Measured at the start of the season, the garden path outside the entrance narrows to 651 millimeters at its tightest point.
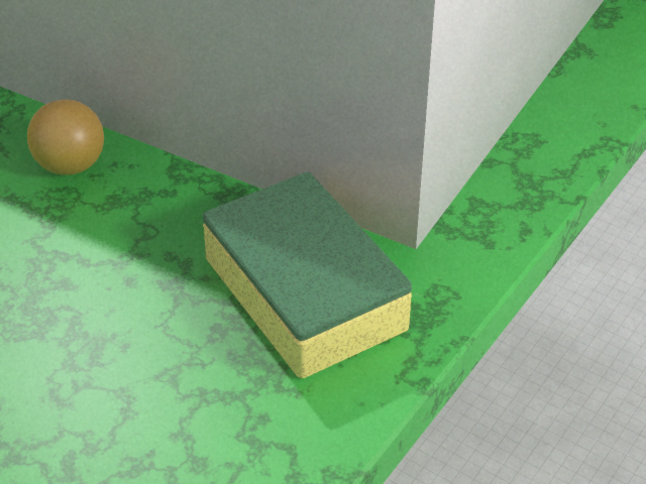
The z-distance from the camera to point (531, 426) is 1540 millimeters.
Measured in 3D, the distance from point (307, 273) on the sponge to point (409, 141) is 85 millimeters.
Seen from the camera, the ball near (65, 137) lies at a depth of 709 millimeters.
